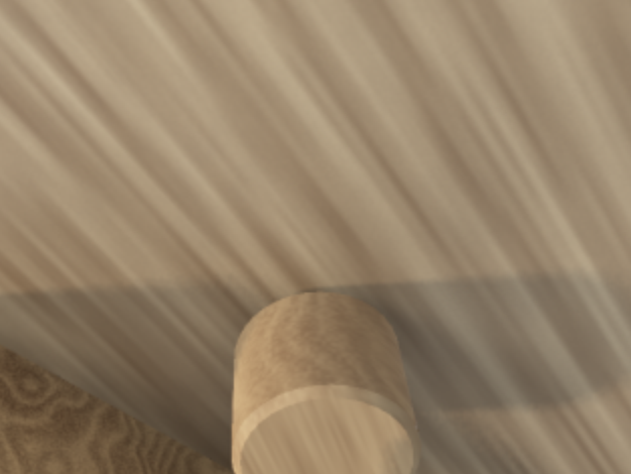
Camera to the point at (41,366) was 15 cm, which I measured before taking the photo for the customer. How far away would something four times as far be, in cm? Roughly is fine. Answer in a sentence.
That would be 60 cm.
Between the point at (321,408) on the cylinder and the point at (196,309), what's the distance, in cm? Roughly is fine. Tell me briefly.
Straight line: 3 cm.
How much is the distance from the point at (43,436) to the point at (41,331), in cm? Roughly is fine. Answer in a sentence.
It comes to 2 cm.
